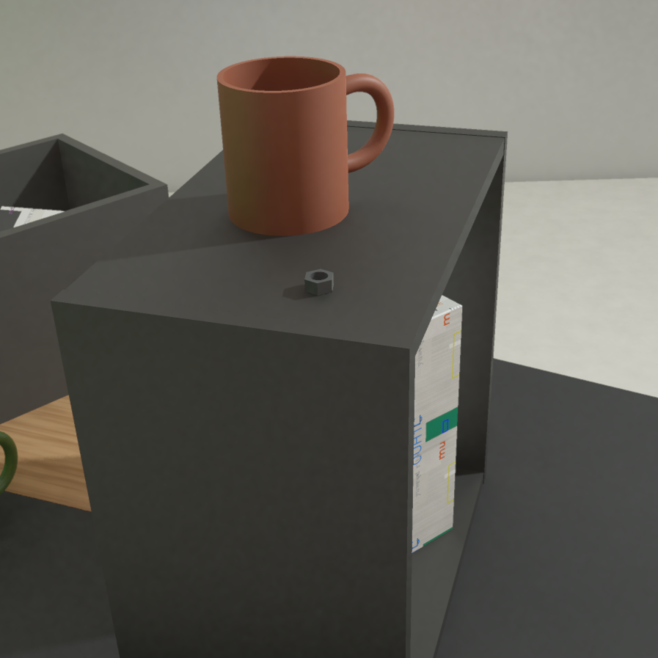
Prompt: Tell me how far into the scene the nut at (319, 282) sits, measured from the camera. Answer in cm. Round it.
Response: 46

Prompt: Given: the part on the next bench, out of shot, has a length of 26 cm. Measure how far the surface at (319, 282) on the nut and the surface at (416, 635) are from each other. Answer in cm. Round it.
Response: 29

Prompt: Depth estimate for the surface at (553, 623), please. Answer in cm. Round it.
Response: 66

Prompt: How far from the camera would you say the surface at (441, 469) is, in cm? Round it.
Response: 68

